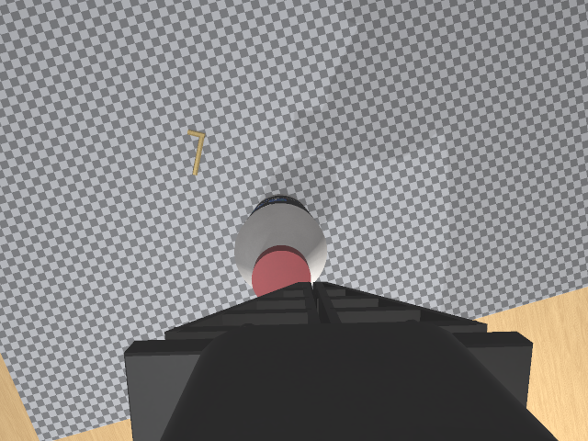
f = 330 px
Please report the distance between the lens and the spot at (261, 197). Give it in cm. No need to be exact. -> 36 centimetres.
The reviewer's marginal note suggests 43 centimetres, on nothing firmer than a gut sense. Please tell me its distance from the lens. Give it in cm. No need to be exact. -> 36 centimetres.
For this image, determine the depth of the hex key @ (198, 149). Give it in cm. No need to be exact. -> 34 centimetres.
